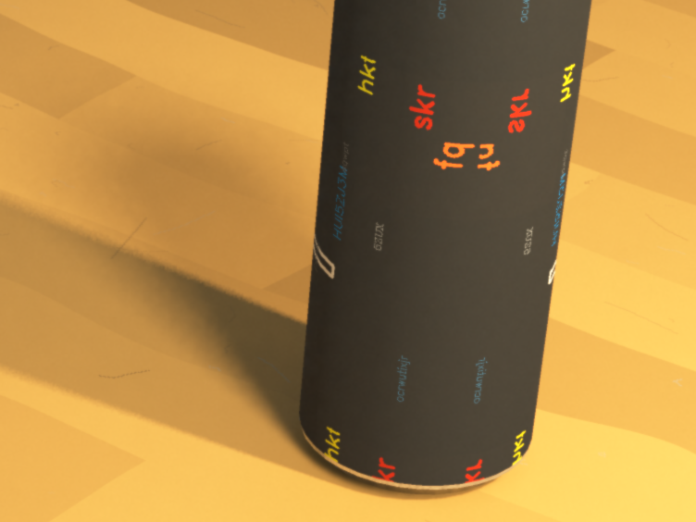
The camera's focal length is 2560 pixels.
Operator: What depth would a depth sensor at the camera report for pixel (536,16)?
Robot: around 50.8 centimetres
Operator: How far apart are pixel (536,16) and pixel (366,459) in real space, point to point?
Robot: around 11 centimetres
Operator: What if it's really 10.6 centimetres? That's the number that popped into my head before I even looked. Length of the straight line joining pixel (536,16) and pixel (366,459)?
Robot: around 11 centimetres
